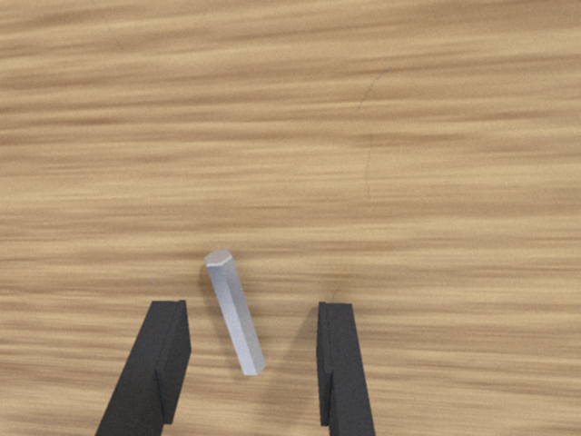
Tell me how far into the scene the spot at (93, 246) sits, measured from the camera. about 138 millimeters
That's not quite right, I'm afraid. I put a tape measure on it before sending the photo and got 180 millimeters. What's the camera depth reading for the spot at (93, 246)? 180 millimeters
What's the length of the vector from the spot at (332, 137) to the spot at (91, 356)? about 160 millimeters
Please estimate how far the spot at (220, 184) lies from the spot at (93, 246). about 63 millimeters
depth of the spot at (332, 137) about 140 millimeters
